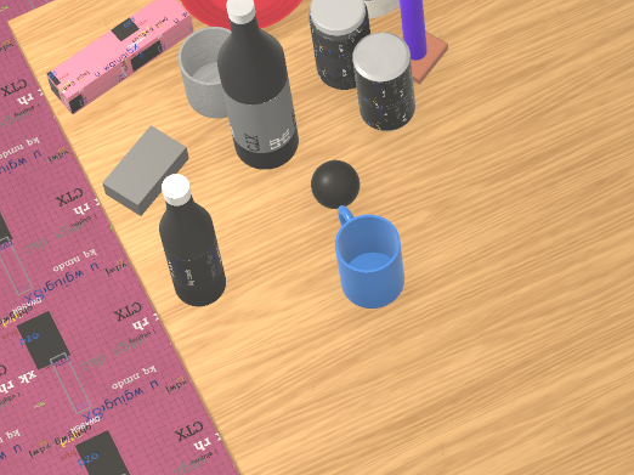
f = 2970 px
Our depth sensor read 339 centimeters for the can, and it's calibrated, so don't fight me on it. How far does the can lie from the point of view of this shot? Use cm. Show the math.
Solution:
Distance from the camera = 339.0 cm (given)
There's nothing to calculate: the depth is 339.0 cm.
